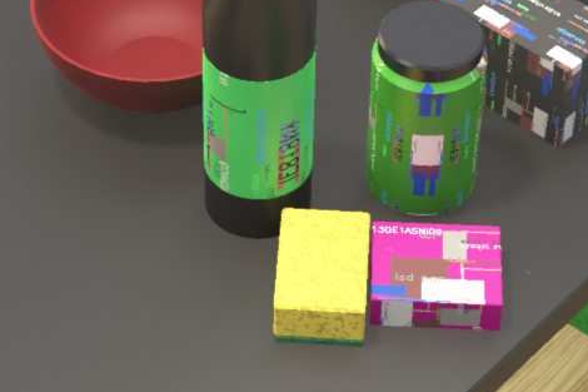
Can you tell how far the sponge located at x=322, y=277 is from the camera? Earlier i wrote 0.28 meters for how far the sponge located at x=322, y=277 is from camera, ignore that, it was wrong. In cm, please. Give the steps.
Physical size ≈ 5.9 cm
Edges: (277, 275), (365, 279)
Size in the image = √((365 − 277)² + (279 − 275)²) = 88 px
Focal length ≈ 2310 px
Distance from the camera = focal length × physical size ÷ size in the image = 2310 × 5.9 ÷ 88 = 154.9 cm
